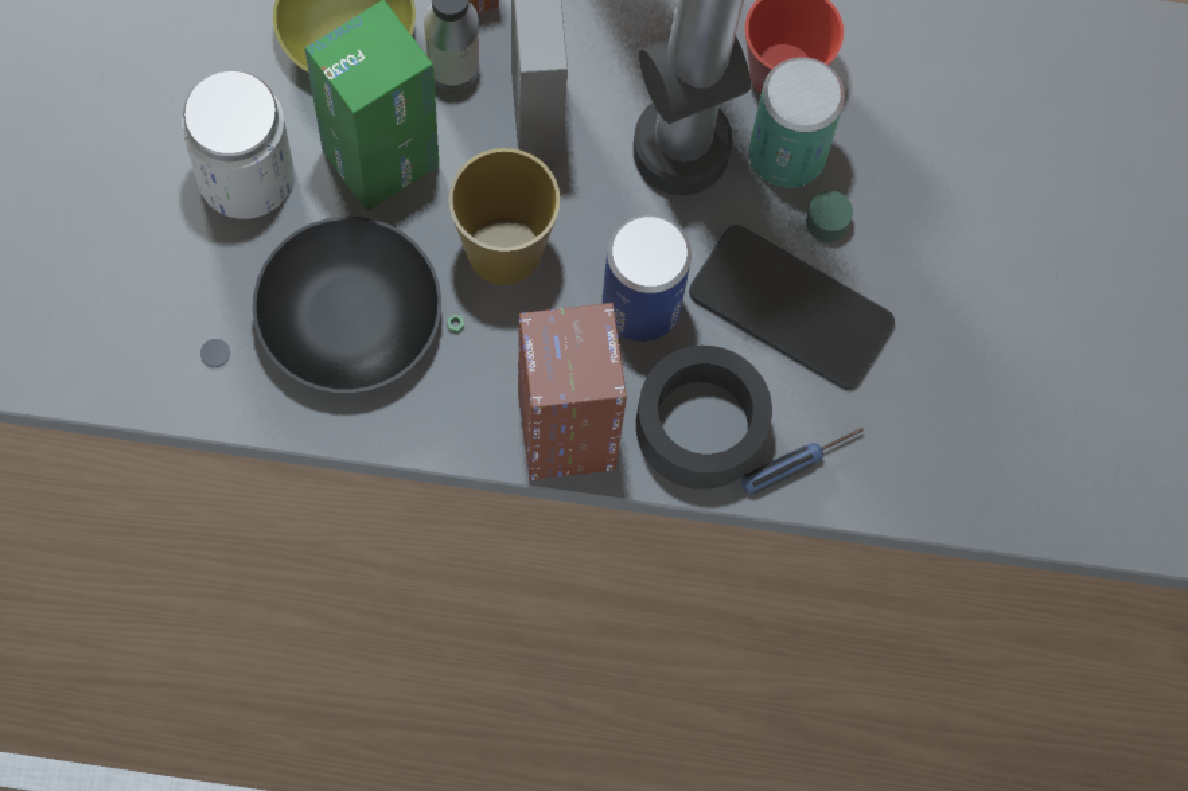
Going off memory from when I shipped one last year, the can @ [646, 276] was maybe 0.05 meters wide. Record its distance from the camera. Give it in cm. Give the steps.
True size ~ 6.3 cm
Edges: (606, 269), (685, 285)
Size in pixels = sqrt((685 - 606)**2 + (285 - 269)**2) = 81 px
Focal length ~ 2420 px
Depth = focal length * true size / size in pixels = 2420 * 6.3 / 81 = 188.2 cm
